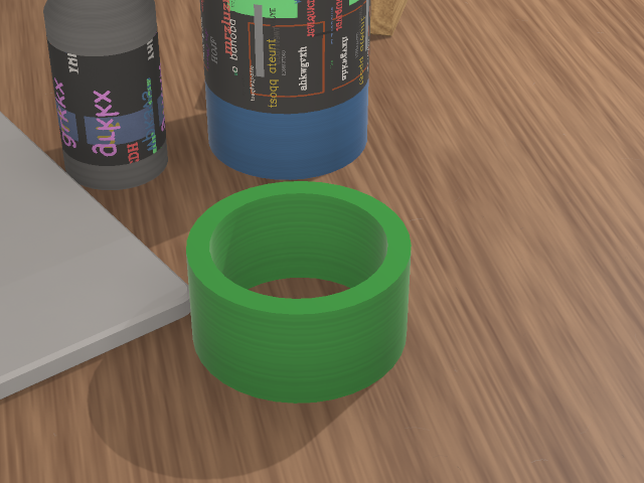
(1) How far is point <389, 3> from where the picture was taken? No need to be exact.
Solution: 79 centimetres
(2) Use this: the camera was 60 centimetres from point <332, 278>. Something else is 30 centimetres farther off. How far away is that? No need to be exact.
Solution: 90 centimetres
